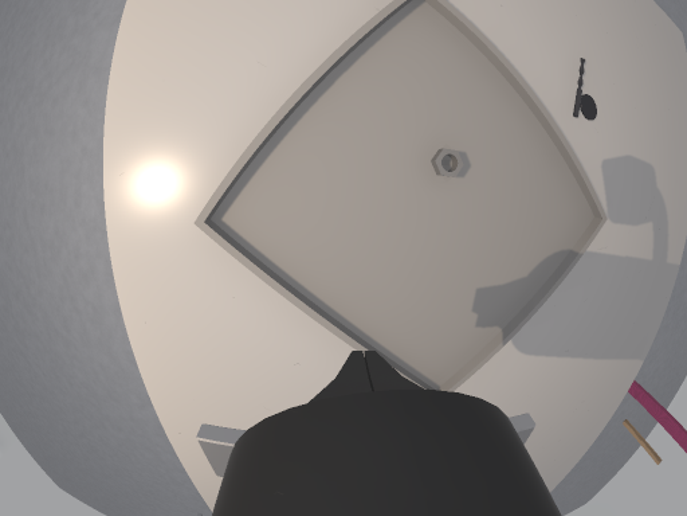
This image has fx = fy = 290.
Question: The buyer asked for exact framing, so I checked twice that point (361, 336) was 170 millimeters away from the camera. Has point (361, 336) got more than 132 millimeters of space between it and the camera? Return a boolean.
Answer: True

